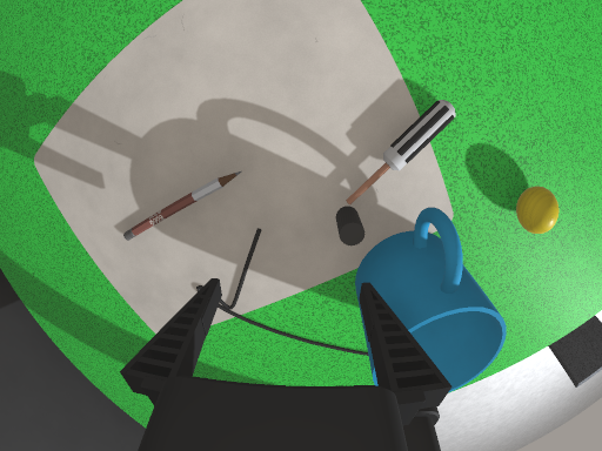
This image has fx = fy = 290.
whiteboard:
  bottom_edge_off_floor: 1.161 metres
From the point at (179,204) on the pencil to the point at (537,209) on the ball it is 0.277 metres.
